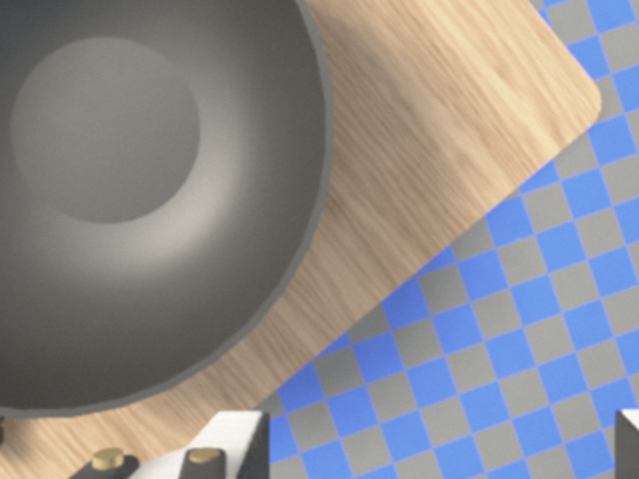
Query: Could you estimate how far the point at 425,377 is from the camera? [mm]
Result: 312
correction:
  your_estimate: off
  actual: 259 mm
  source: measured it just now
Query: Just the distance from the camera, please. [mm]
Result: 259
